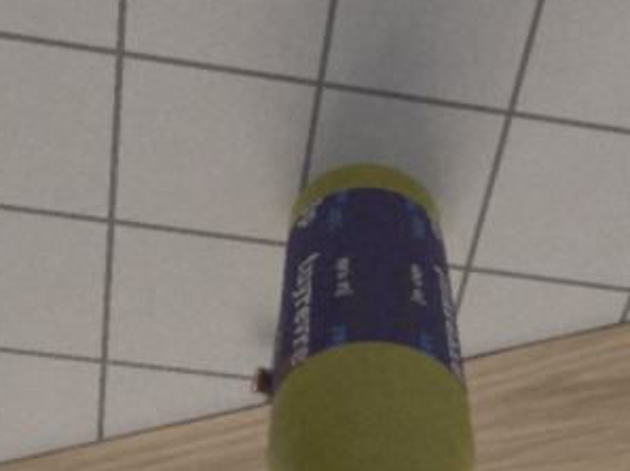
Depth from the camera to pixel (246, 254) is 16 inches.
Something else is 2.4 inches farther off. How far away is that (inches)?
18.4
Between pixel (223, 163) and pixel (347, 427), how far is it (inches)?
5.8
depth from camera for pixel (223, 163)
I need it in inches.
15.1
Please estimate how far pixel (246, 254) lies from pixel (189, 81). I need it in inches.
3.1
